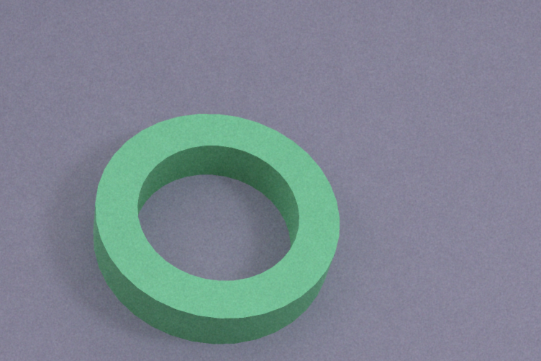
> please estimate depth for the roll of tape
56.6 cm
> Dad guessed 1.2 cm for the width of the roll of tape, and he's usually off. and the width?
11.3 cm
